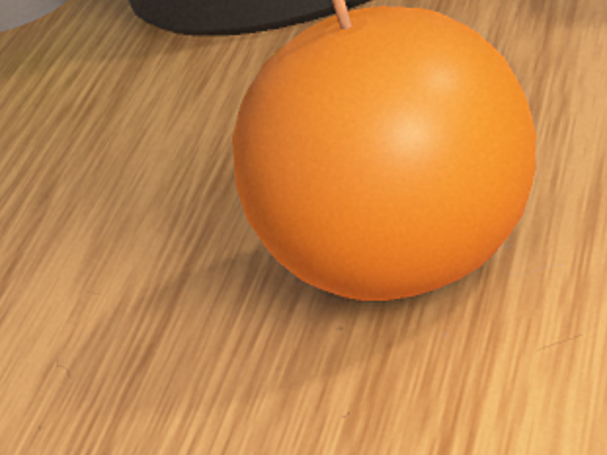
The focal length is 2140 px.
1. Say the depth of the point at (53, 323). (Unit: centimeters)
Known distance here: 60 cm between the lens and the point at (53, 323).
Relative to the camera, the point at (53, 323) sits at a depth of 60 centimeters.
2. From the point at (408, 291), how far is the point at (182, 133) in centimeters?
Taking depth into account, the point at (408, 291) and the point at (182, 133) are 17.9 centimeters apart.
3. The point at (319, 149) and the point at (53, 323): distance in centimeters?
In the real scene, the point at (319, 149) and the point at (53, 323) are separated by 12.2 centimeters, point to point.
